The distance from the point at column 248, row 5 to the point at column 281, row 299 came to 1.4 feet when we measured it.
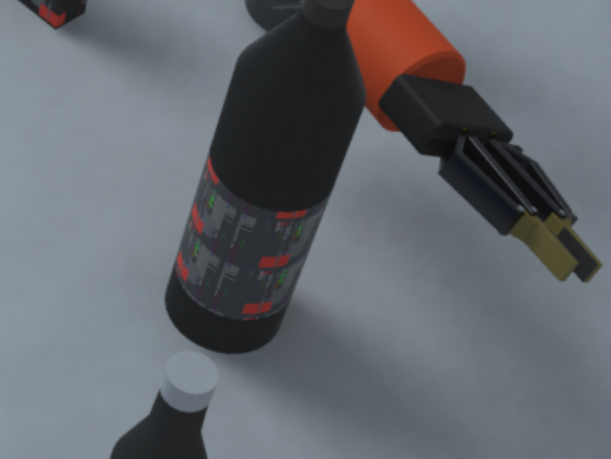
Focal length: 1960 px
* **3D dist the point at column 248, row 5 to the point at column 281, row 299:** 1.4 feet
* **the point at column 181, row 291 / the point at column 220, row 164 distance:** 0.5 feet
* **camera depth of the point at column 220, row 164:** 5 feet
